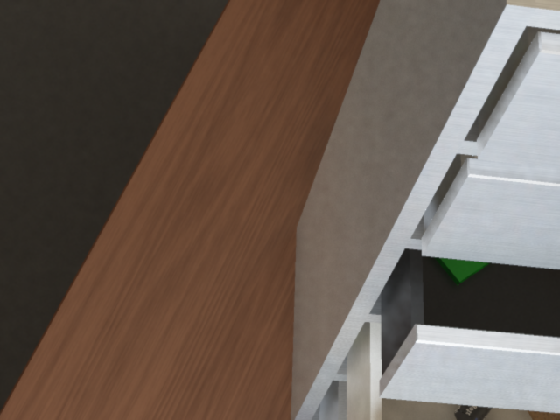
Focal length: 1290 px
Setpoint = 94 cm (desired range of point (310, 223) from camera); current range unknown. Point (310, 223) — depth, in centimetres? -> 111.7 cm
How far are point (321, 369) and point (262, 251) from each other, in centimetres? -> 21.8 cm
